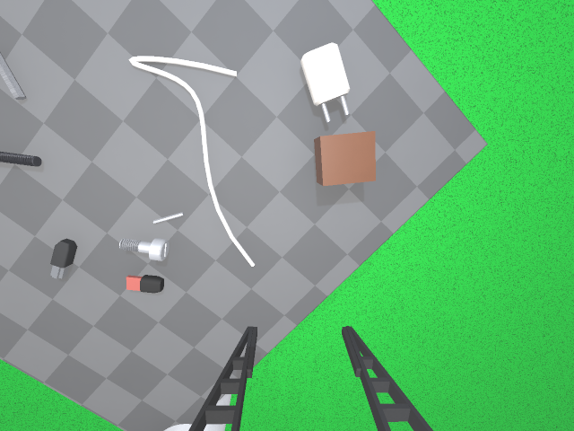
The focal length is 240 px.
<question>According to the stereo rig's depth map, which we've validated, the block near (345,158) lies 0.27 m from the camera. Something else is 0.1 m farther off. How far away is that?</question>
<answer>0.37 m</answer>
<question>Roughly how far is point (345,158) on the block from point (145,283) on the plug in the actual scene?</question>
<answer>about 0.301 m</answer>
